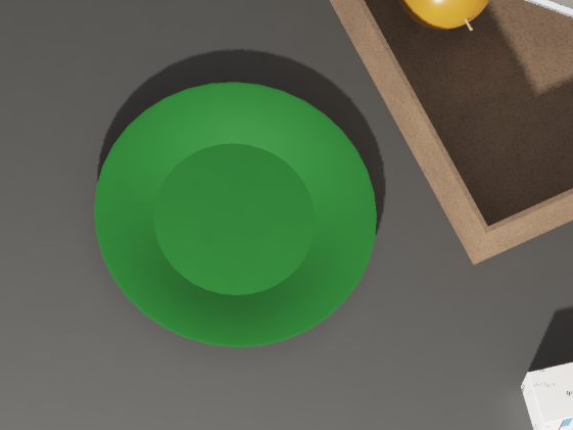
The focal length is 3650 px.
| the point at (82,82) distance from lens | 3 metres |
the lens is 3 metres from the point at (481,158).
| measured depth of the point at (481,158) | 3 metres |
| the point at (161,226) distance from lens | 3 metres |
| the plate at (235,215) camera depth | 3 metres |
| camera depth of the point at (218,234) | 3 metres |
